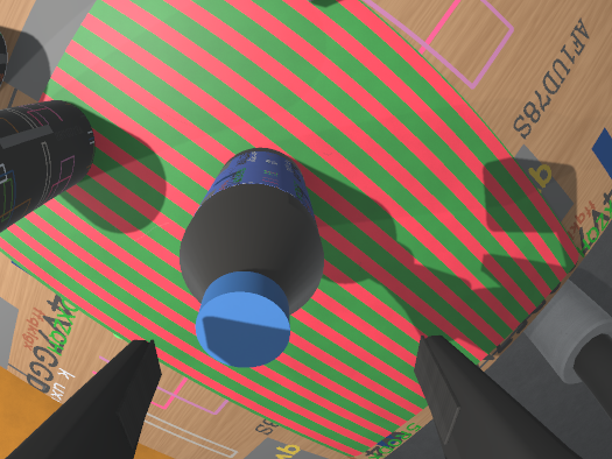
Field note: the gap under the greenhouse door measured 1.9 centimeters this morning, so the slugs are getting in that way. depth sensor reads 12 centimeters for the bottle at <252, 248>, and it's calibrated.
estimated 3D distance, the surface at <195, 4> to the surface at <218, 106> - 6.4 centimeters
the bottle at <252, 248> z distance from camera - 12 centimeters
